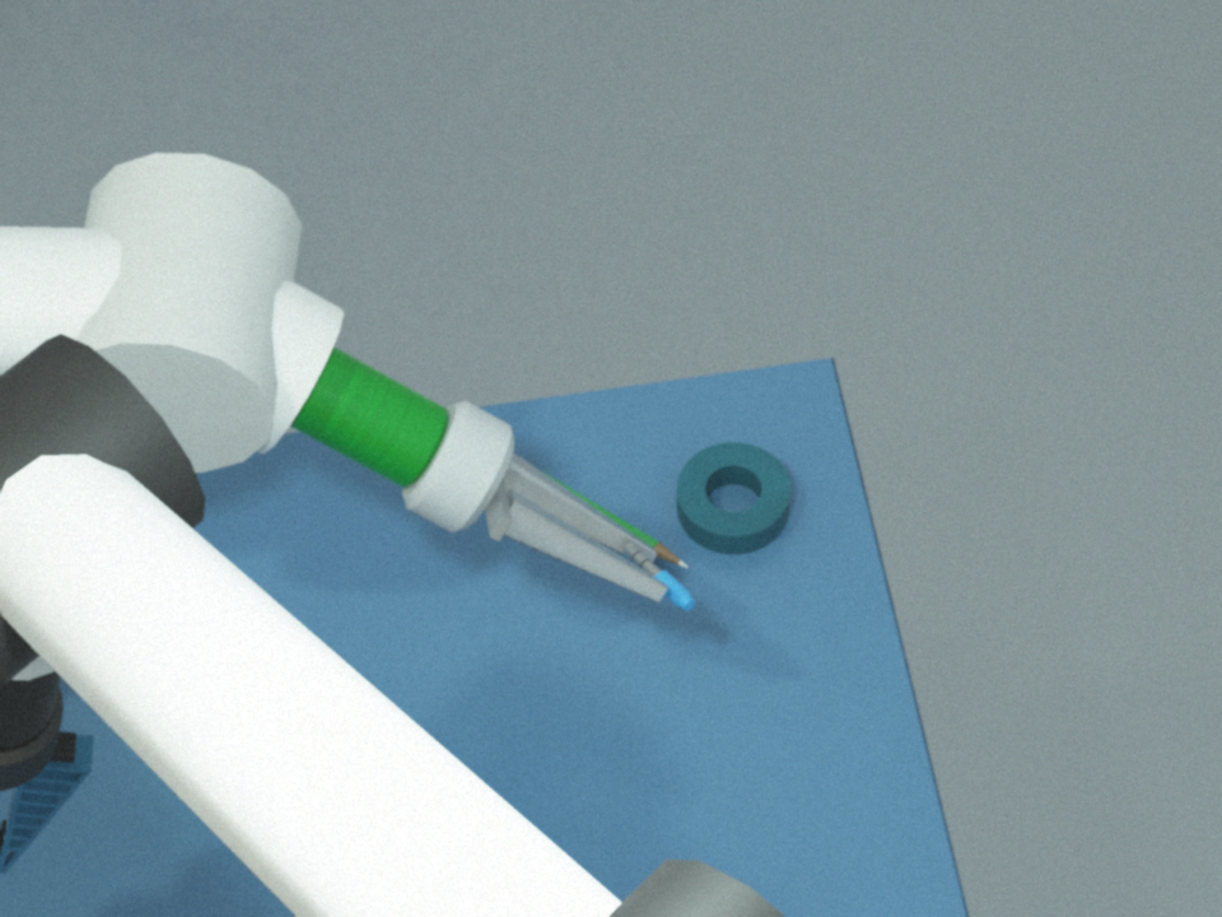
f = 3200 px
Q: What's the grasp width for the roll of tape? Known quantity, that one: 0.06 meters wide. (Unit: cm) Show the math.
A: Actual span = 6.0 cm (as stated)
Answer: 6.0 cm
